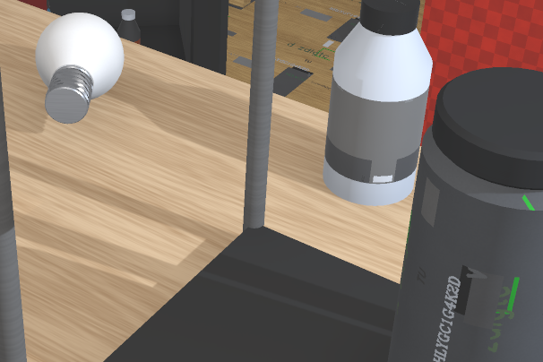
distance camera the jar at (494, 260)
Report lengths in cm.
38.6

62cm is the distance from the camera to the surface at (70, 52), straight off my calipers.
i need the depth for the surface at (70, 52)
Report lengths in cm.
62

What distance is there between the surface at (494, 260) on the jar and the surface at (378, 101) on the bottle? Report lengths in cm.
19.7

